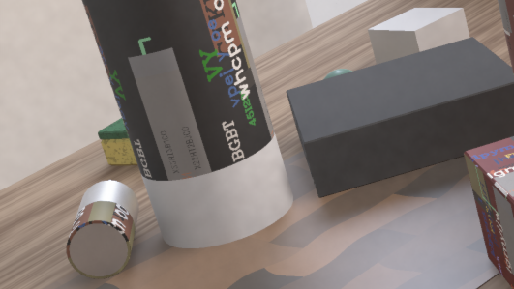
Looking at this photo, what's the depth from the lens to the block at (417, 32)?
72 centimeters

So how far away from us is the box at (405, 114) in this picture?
55.4 centimeters

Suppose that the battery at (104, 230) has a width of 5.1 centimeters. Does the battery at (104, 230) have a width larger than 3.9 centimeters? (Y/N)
Y

